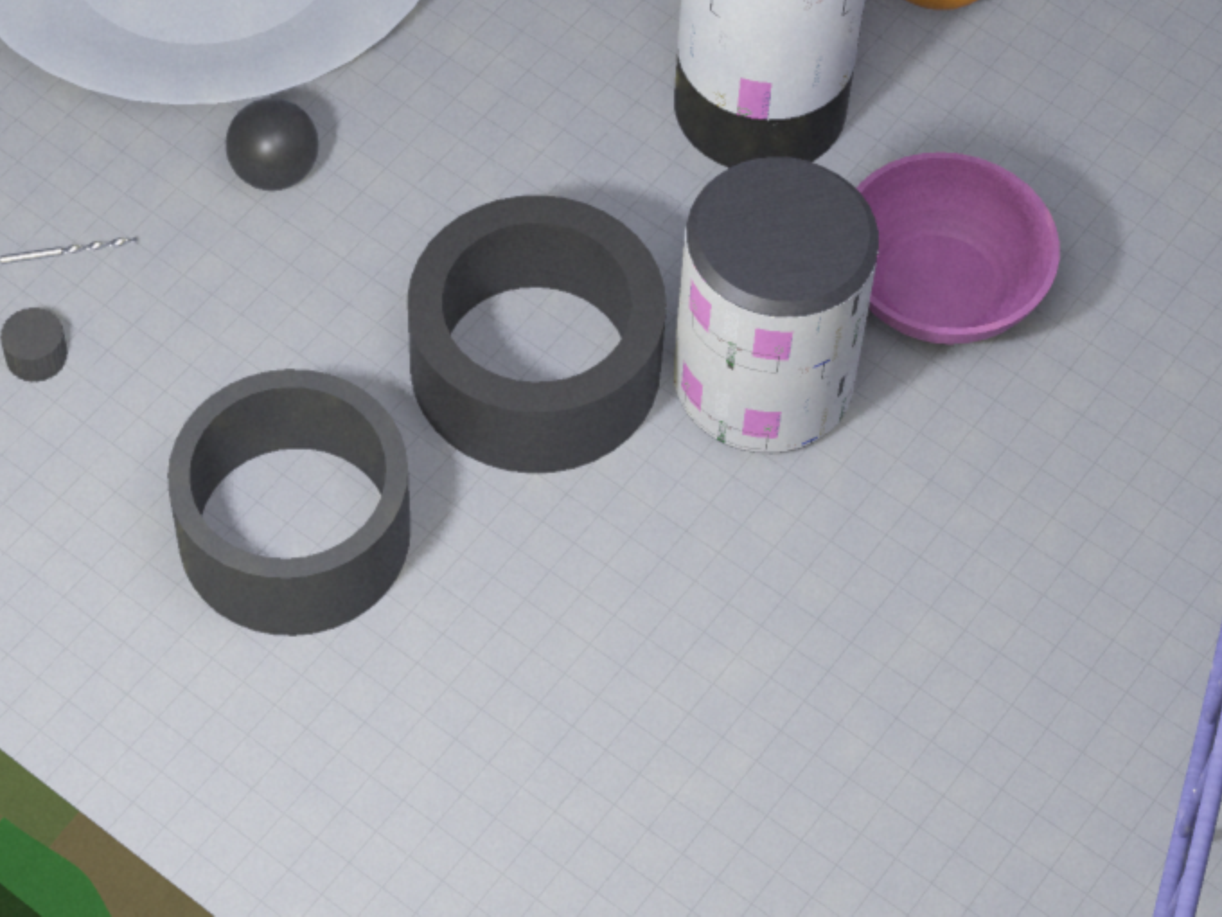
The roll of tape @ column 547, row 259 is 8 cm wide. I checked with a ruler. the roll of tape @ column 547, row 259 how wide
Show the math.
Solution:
Physical span: about 8.0 cm (your figure)
There's nothing to calculate: the width is 8.0 cm.
